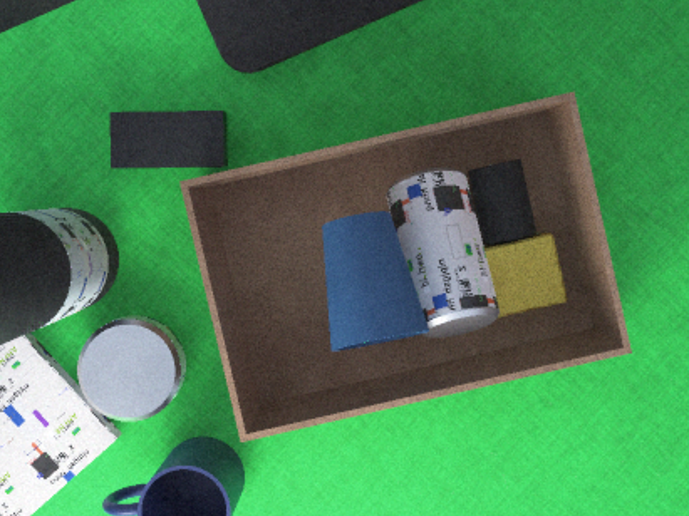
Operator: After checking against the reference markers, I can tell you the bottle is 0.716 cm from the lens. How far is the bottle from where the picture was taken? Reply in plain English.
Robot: I think there's been a mix-up: it looks like 0.716 m, not 0.716 cm.
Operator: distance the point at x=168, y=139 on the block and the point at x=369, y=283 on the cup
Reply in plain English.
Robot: I'd say 0.232 m.
